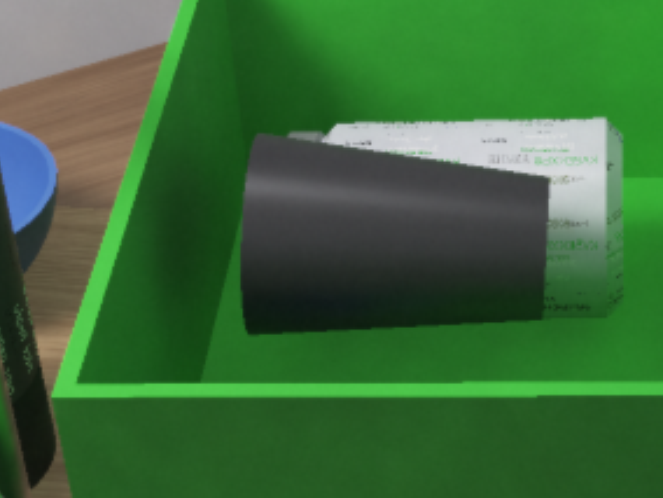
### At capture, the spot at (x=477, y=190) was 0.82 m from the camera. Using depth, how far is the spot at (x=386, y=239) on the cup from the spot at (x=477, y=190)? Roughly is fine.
0.04 m

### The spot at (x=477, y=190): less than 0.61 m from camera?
no

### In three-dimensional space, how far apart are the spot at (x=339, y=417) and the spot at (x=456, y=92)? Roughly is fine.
0.34 m

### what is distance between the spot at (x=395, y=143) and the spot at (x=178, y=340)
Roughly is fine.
0.12 m

